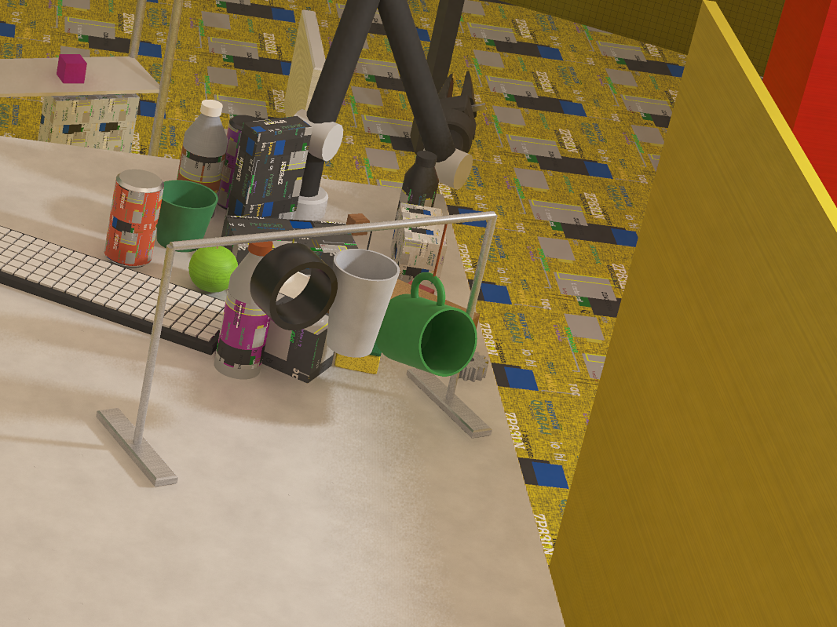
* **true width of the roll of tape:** 10 centimetres
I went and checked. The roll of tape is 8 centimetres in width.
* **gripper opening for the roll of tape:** 8 centimetres
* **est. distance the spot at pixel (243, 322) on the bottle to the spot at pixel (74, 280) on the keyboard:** 22 centimetres
